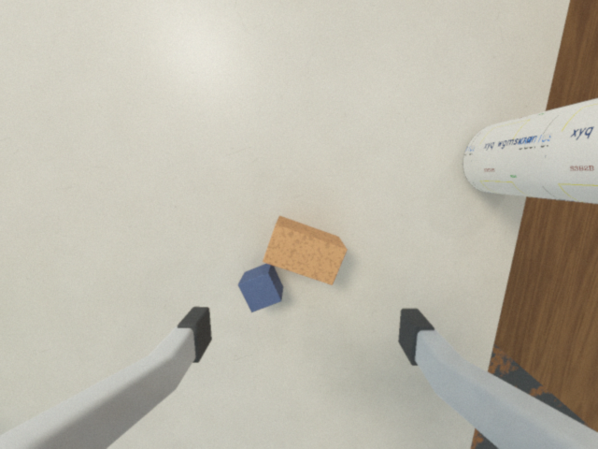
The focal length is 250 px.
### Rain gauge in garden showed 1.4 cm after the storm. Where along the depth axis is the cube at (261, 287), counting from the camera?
That's 23.9 cm.

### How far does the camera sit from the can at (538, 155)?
16.7 cm, roughly.

